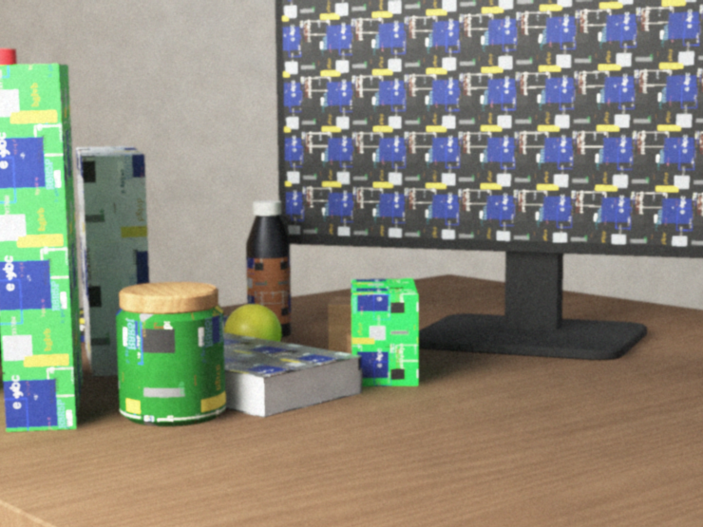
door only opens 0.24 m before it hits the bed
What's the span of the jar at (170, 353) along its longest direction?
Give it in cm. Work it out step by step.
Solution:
Depth ~ 120.1 cm
Edges: (168, 282), (172, 425)
Span in pixels = sqrt((172 - 168)**2 + (425 - 282)**2) = 143 px
Focal length ~ 1460 px
Physical span = depth * span in pixels / focal length = 120.1 * 143 / 1460 = 11.8 cm
